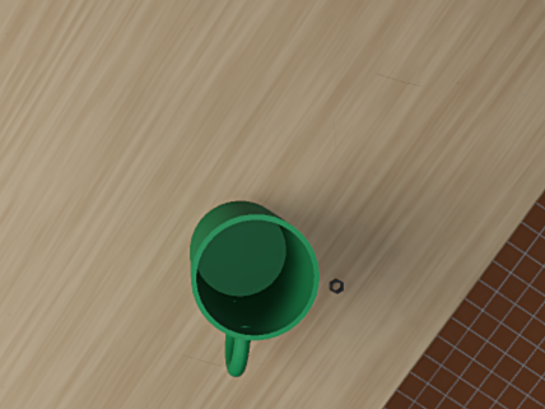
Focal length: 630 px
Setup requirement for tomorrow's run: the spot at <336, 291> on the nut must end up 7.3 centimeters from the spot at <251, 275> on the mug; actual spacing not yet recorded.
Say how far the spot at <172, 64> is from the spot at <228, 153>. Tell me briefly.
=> Around 7.4 centimeters.
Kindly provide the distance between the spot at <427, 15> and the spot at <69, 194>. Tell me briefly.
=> 28 centimeters or so.
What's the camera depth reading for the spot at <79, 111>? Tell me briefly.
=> Roughly 43.7 centimeters.
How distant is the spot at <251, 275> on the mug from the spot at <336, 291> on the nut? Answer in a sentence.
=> It's about 6.3 centimeters.
